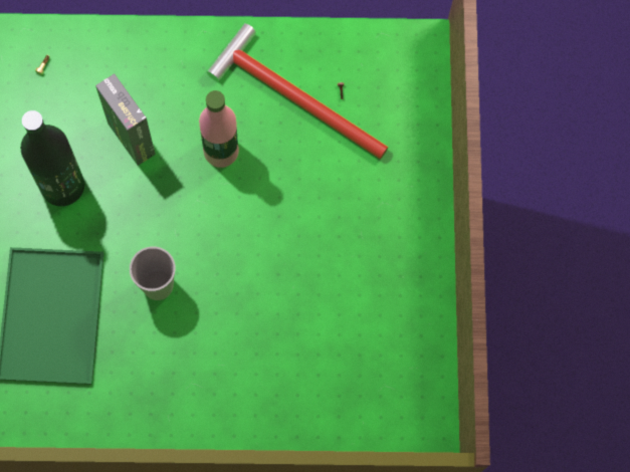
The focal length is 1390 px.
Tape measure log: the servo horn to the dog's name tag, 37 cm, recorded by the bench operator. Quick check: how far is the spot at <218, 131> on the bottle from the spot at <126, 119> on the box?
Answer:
It's about 15 cm.
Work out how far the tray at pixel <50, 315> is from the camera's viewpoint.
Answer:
I'd say 227 cm.
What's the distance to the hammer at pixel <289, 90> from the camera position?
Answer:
About 237 cm from the camera.
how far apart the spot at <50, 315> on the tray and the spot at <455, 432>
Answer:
Somewhere around 69 cm.
